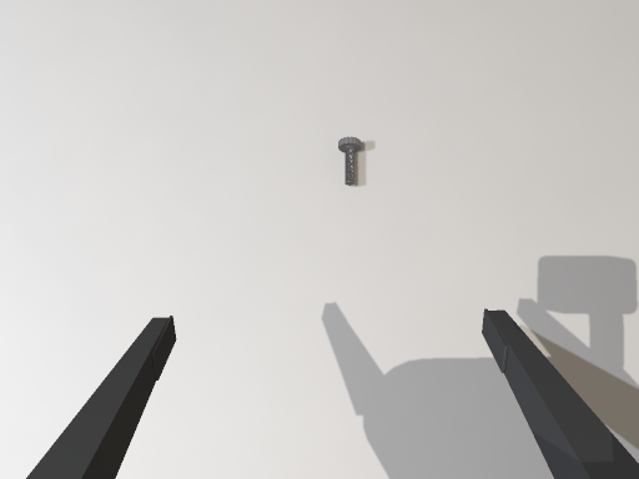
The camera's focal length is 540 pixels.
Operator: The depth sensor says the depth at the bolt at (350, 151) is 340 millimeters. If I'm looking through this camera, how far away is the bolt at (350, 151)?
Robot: 340 millimeters
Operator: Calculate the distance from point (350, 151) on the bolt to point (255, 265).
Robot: 92 millimeters
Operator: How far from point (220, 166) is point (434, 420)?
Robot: 203 millimeters
